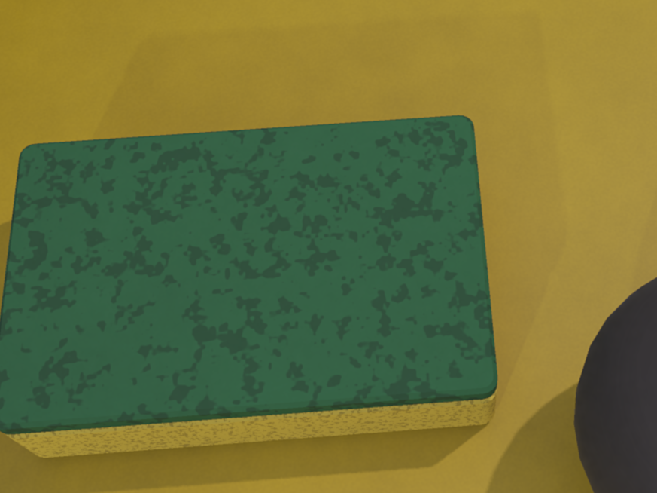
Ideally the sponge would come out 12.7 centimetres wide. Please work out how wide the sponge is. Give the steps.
Distance ≈ 24.0 cm
Edges: (223, 131), (246, 442)
Apparent size = √((246 - 223)² + (442 - 131)²) = 312 px
Focal length ≈ 1010 px
Physical size = distance · apparent size / focal length = 24.0 · 312 / 1010 = 7.4 cm
